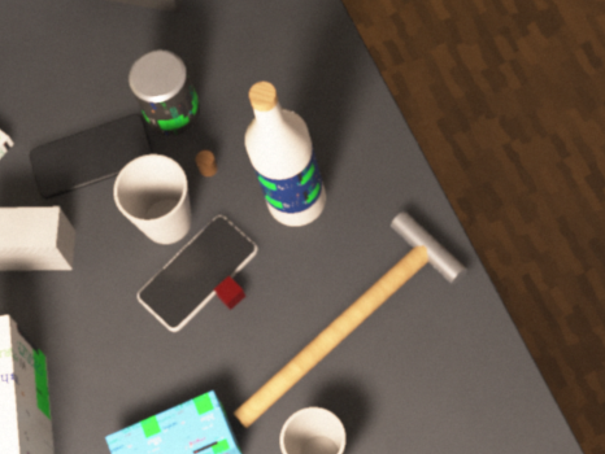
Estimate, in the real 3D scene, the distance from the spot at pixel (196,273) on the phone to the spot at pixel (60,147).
About 0.27 m.

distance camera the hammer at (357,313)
About 2.01 m.

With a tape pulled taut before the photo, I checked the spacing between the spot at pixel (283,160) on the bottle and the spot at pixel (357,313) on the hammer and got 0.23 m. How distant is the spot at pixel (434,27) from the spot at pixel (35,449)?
About 1.34 m.

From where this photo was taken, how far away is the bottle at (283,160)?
About 1.94 m.

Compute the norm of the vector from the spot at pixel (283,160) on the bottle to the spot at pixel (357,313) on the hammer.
0.23 m.

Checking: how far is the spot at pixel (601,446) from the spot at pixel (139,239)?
About 0.94 m.

